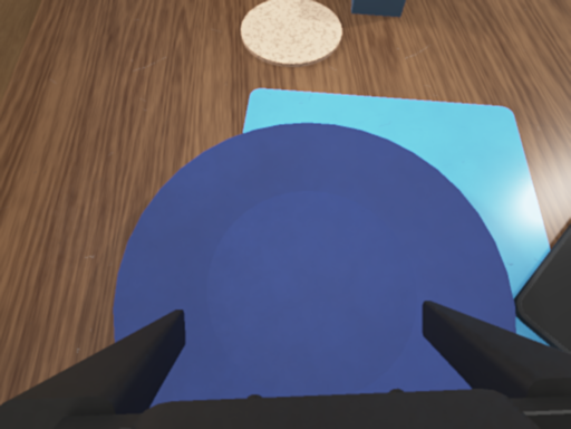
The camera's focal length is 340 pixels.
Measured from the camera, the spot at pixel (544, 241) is 24 cm away.
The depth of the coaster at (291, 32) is 33.4 cm.
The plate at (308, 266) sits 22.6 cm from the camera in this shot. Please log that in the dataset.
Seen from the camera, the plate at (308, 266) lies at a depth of 22.6 cm.
